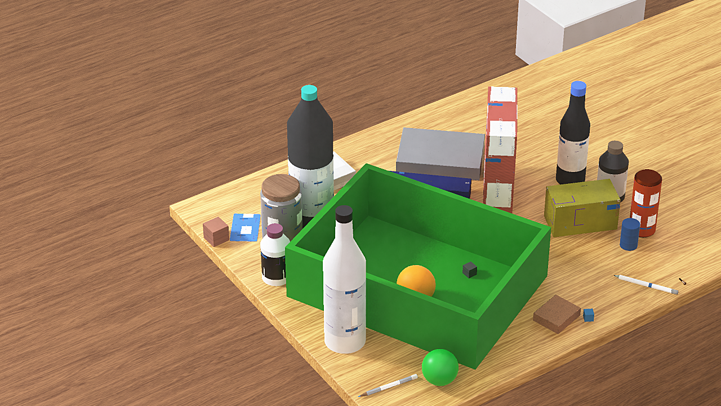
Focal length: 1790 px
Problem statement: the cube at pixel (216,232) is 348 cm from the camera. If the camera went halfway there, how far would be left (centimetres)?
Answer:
Going by the figure you gave, it's 174 cm.
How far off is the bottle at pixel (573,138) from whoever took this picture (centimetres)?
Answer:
The depth is 357 cm.
